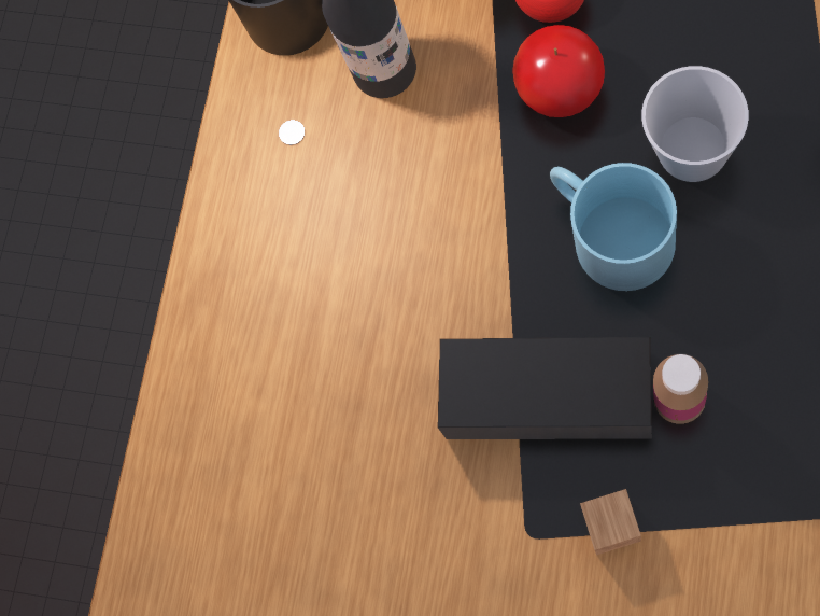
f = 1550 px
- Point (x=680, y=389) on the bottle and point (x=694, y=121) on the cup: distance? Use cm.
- That's roughly 28 cm.
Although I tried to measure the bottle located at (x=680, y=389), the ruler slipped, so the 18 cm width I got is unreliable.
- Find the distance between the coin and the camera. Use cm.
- That's 143 cm.
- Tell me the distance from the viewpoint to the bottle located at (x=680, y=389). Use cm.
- The camera is 122 cm from the bottle located at (x=680, y=389).
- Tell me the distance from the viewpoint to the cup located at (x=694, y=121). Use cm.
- Depth: 139 cm.
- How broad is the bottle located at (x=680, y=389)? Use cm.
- Around 4 cm, I'd say.
